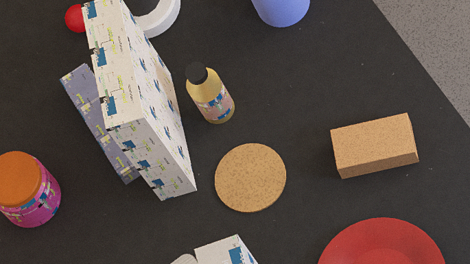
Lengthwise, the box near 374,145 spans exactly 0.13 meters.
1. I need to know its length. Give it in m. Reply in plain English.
0.13 meters end to end.
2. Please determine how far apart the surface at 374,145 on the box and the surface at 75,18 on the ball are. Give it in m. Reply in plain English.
I get 0.59 meters.
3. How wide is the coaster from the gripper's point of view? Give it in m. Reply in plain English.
0.12 meters
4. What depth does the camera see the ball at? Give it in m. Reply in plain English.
The depth is 3.36 meters.
